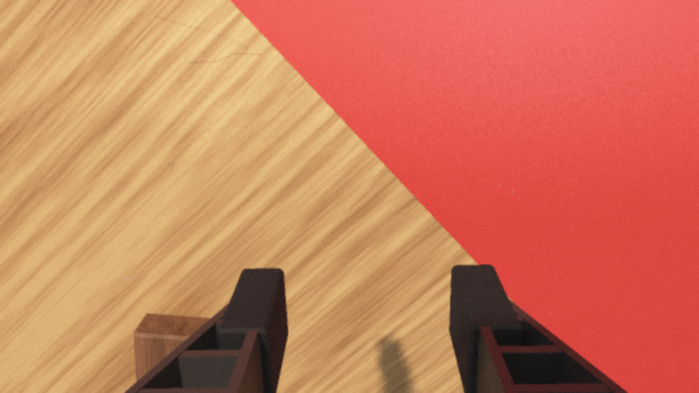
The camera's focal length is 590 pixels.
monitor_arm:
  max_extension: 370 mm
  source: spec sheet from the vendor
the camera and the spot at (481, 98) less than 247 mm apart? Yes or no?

yes

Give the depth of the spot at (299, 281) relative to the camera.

230 mm

